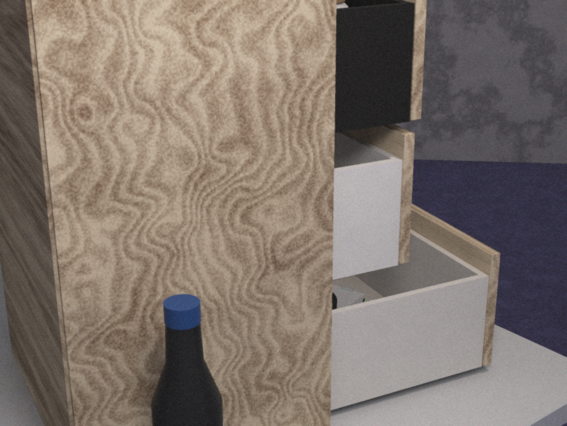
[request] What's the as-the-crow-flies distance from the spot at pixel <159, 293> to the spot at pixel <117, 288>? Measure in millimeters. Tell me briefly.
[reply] approx 41 millimeters
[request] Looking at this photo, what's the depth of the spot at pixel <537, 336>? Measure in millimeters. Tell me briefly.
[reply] That's 2446 millimeters.
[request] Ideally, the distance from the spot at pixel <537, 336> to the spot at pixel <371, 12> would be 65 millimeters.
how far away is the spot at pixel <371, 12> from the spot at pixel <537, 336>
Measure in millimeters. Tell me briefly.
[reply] I'd say 1762 millimeters.
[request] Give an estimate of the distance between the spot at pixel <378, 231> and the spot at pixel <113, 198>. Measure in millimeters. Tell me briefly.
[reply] Somewhere around 291 millimeters.
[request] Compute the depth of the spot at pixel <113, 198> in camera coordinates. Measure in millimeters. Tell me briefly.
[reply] The camera is 791 millimeters from the spot at pixel <113, 198>.
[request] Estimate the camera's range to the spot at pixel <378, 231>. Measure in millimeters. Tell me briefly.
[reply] The spot at pixel <378, 231> sits about 951 millimeters away.
